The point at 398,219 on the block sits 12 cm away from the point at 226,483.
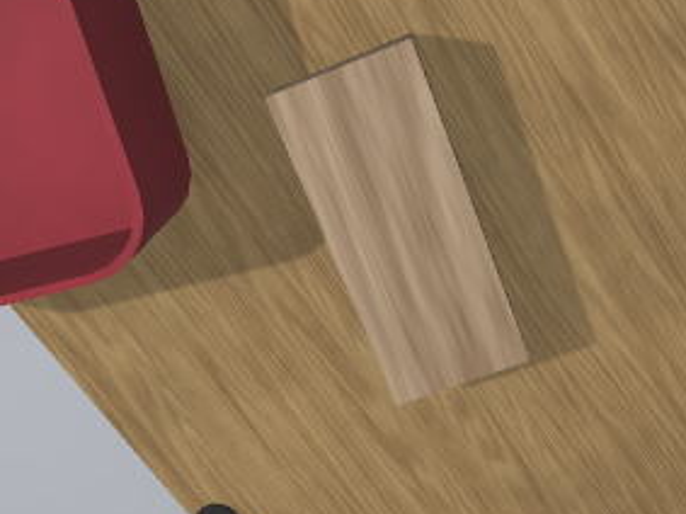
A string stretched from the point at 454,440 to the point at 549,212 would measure 8.3 cm.
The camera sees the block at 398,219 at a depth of 24.6 cm.
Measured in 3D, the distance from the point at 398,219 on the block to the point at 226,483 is 12 cm.
